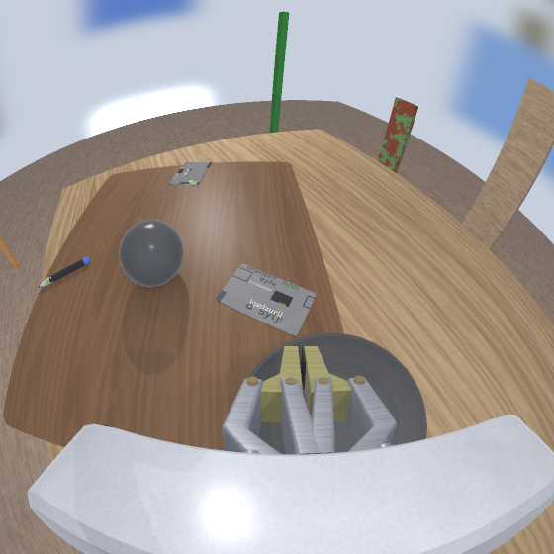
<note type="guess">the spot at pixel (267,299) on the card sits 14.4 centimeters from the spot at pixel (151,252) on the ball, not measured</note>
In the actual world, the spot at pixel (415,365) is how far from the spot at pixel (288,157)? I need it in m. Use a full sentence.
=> Between the spot at pixel (415,365) and the spot at pixel (288,157), the distance is 0.421 m.
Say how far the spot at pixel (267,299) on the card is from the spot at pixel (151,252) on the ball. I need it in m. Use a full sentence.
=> As the crow flies, the spot at pixel (267,299) on the card to the spot at pixel (151,252) on the ball is 0.117 m.
